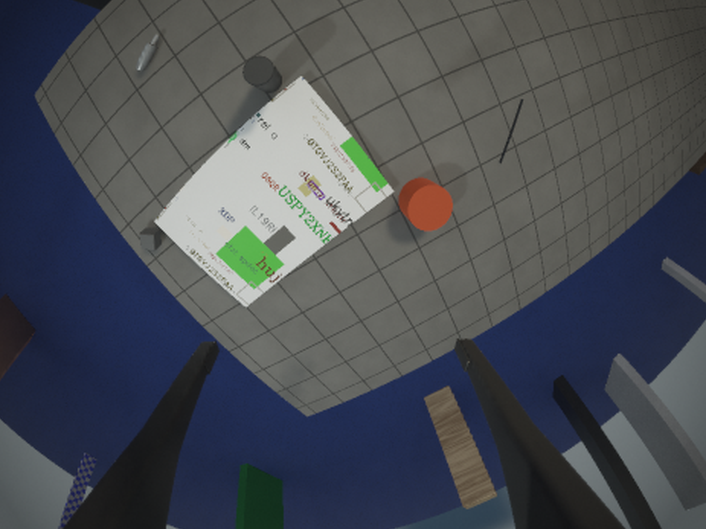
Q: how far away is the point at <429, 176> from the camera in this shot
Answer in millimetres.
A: 276
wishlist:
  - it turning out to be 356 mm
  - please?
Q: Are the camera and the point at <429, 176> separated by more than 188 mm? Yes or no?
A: yes
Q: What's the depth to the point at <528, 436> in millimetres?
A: 69
